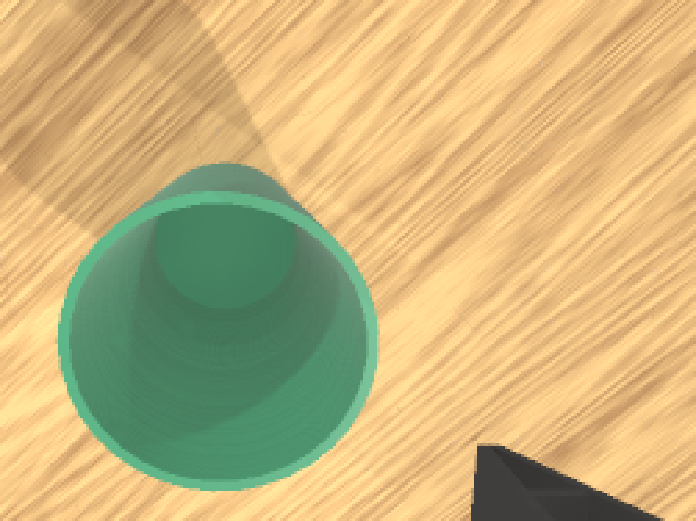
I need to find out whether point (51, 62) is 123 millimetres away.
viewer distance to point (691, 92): 341 millimetres.
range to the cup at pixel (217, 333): 319 millimetres.
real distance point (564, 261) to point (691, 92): 72 millimetres.
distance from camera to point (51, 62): 311 millimetres.
